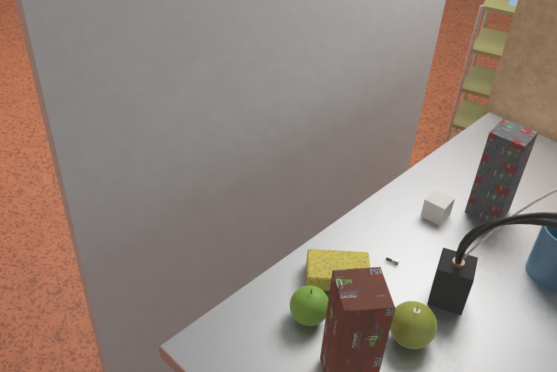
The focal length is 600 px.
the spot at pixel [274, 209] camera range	1388 mm
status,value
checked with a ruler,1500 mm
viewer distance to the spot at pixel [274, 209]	1500 mm
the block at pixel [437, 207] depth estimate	1267 mm
